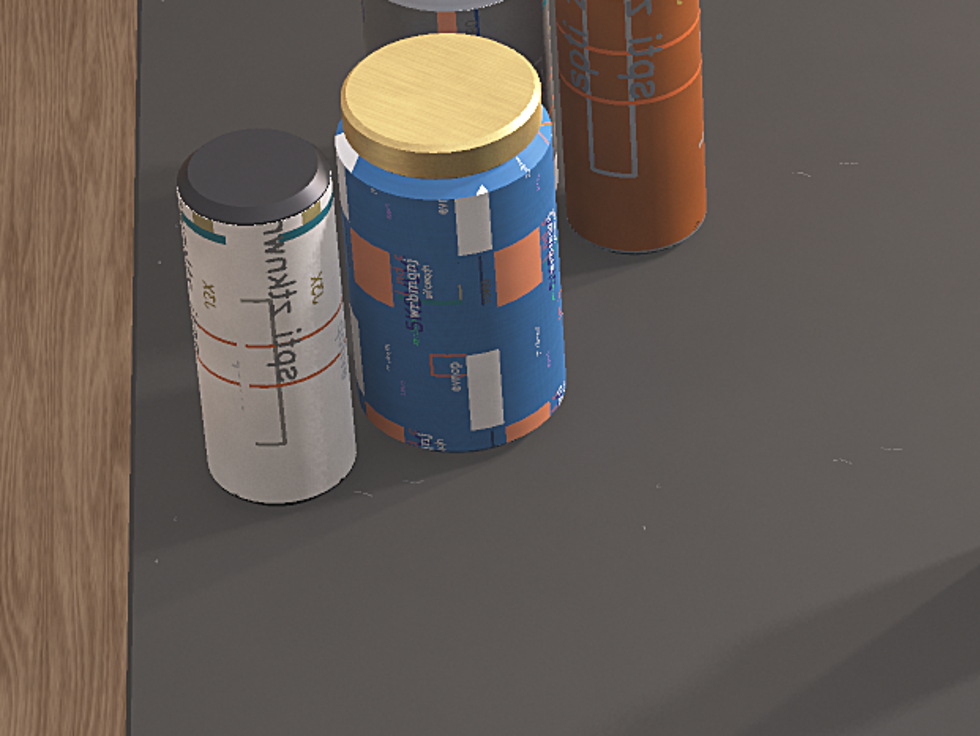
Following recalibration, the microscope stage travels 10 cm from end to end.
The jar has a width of 7 cm.
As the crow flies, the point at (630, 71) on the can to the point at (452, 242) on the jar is 13 cm.
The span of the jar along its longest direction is 15 cm.
